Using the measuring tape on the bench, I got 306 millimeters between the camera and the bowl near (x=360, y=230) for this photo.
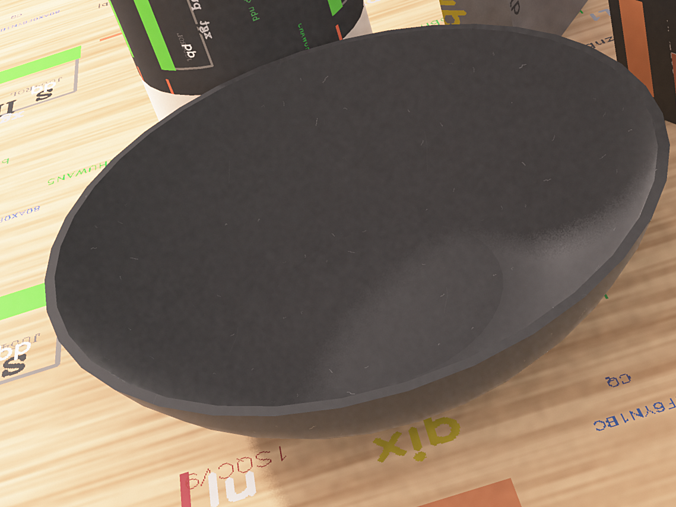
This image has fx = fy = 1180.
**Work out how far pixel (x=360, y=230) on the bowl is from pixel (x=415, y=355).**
53 millimeters

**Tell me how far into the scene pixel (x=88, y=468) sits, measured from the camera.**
267 millimeters

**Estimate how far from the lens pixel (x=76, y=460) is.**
270 millimeters

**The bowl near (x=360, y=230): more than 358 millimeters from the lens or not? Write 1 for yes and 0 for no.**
0

